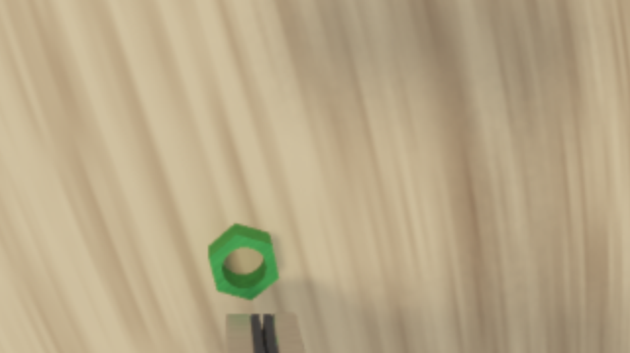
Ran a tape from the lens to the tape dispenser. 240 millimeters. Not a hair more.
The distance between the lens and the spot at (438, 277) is 170 millimeters.
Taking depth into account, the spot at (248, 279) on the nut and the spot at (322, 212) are 26 millimeters apart.
